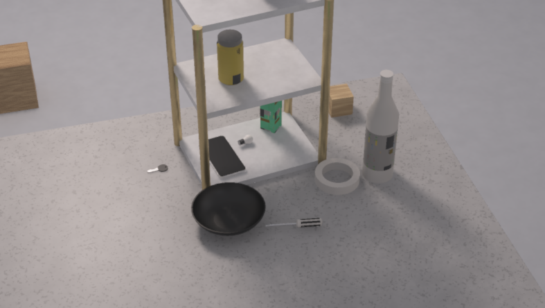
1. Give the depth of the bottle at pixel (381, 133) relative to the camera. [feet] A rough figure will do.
Approximately 8 feet
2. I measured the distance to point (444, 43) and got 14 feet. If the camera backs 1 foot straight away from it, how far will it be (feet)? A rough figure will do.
15 feet
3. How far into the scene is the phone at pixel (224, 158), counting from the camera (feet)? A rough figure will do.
Approximately 8 feet
